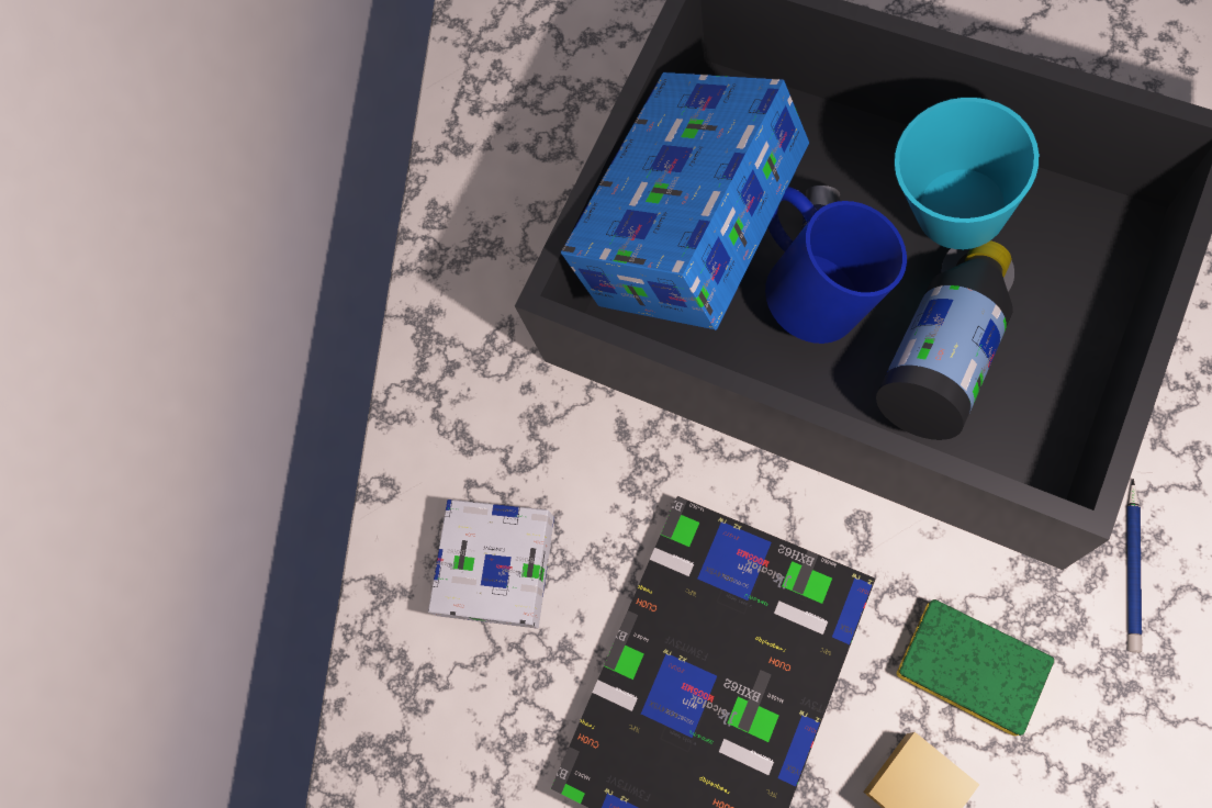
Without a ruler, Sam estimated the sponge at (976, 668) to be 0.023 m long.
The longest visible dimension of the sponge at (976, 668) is 0.086 m.
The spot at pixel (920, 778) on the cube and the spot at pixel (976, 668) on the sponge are 0.084 m apart.
